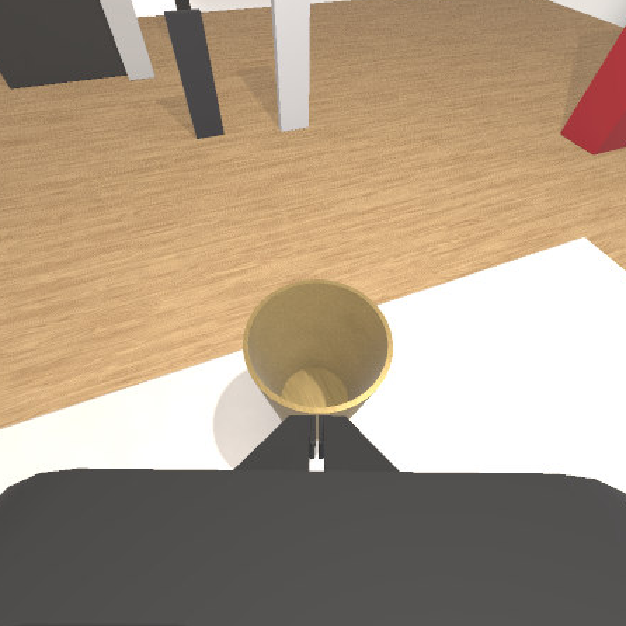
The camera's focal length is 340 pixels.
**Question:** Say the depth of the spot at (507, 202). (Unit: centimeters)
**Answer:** 167.3 cm, roughly.

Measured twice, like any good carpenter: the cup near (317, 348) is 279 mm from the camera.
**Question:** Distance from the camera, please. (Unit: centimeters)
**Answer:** That's 27.9 cm.

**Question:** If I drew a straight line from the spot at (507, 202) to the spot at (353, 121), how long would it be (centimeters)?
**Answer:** Straight line: 106.7 cm.

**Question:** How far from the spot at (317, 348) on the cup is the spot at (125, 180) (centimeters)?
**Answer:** It comes to 186.8 cm.

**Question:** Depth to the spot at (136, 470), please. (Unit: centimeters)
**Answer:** That's 7.9 cm.

